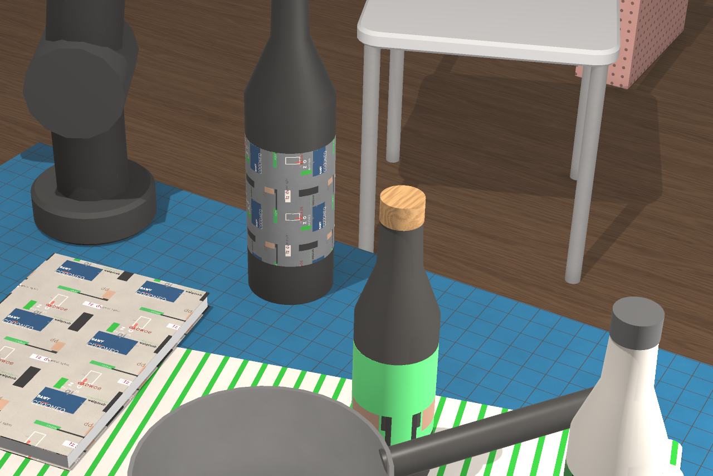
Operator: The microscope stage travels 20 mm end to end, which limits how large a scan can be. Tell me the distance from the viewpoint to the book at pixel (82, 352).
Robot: Approx. 1118 mm.
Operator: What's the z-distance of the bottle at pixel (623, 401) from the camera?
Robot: Approx. 825 mm.
